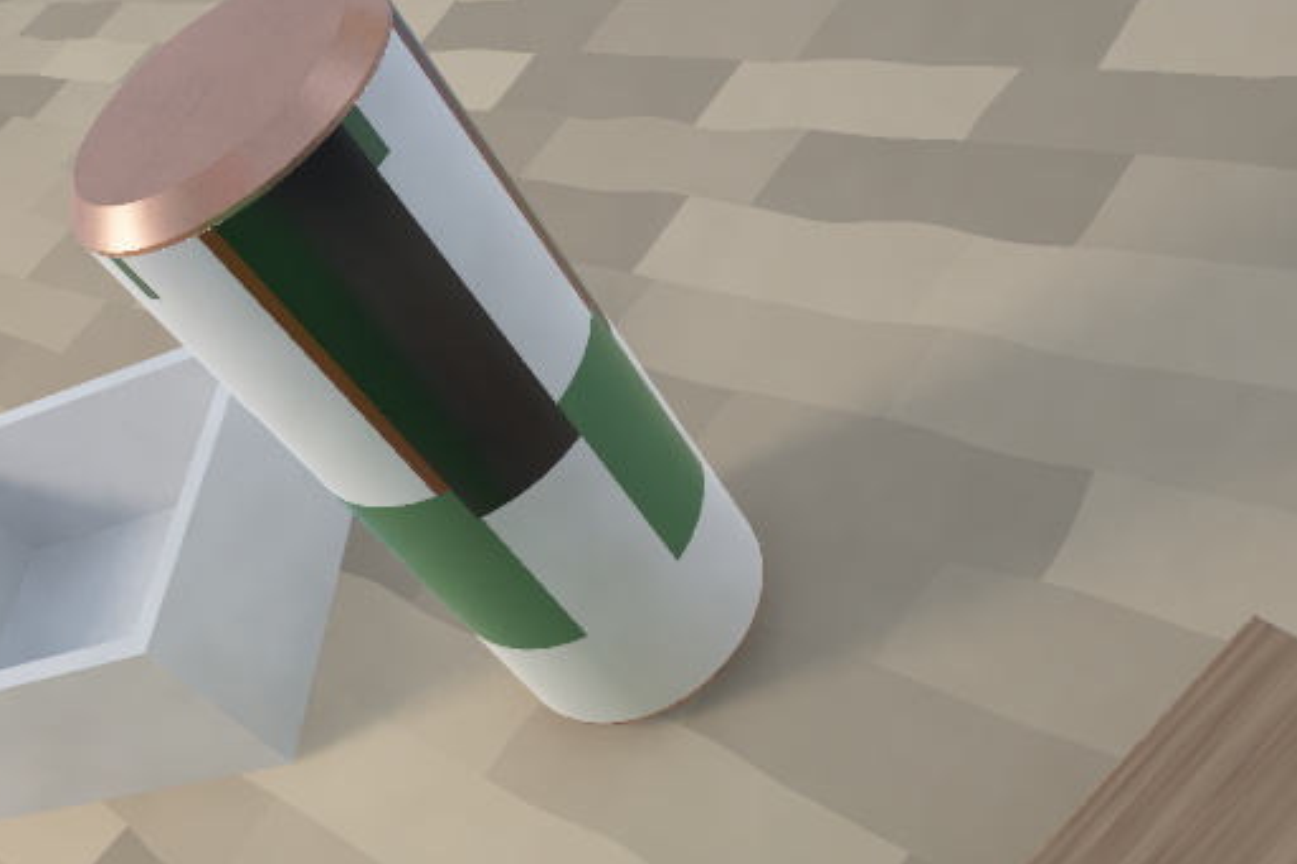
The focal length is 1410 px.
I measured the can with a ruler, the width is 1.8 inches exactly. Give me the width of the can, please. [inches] 1.8 inches wide.
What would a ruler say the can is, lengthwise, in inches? 5 inches.
